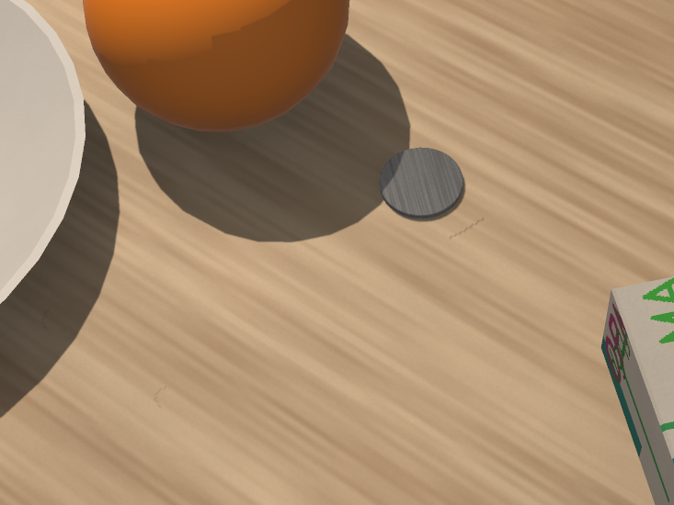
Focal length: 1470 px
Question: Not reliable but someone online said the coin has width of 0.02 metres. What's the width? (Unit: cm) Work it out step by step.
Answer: Distance: about 44.3 cm
Opposite edges: (380, 183), (462, 183)
Span in the image = 462 - 380 = 82 px
Real span = distance * span in the image / focal length = 44.3 * 82 / 1470 = 2.5 cm
